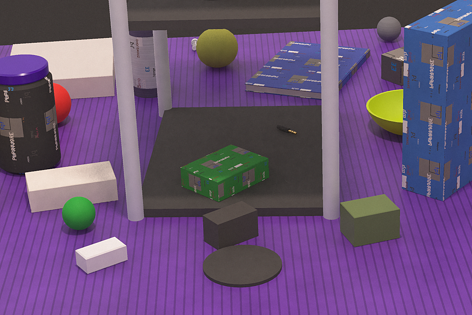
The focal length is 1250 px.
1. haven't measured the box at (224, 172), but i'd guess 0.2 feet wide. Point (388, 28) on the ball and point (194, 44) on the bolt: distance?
1 foot
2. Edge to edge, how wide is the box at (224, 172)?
0.3 feet
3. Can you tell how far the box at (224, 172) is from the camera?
5 feet
